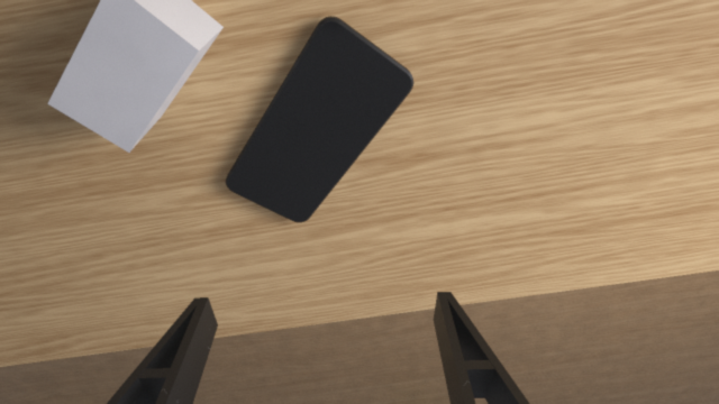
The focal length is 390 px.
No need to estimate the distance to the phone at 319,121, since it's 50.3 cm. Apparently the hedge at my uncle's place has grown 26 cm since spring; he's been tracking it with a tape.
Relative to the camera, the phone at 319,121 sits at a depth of 50.3 cm.
